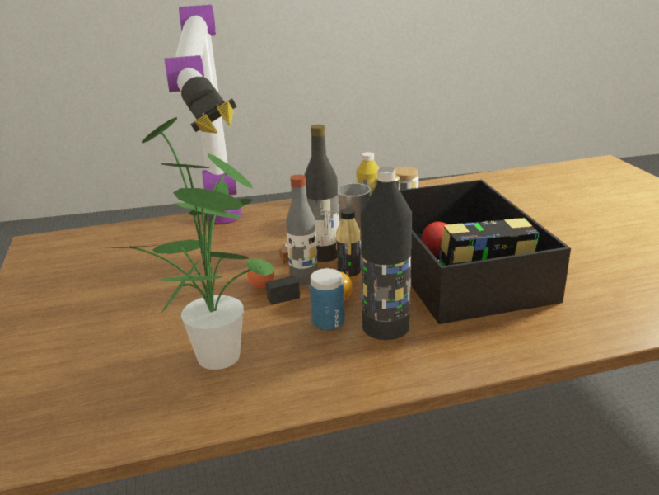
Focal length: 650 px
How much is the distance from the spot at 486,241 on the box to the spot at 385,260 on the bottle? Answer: approx. 0.248 metres
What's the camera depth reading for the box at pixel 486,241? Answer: approx. 1.237 metres
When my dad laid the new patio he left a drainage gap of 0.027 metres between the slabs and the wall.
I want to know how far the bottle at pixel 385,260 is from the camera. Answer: approx. 1.1 metres
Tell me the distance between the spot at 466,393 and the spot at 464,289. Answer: approx. 0.215 metres
